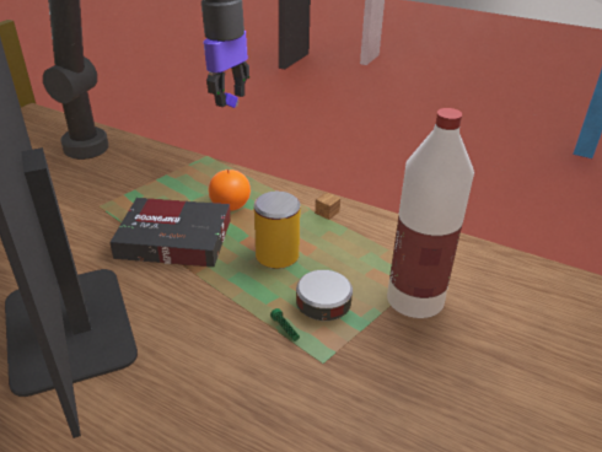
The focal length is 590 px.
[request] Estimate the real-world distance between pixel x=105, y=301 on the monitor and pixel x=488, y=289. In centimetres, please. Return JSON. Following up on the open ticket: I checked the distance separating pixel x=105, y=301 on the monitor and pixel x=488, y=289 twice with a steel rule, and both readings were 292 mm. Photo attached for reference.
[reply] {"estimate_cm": 29.2}
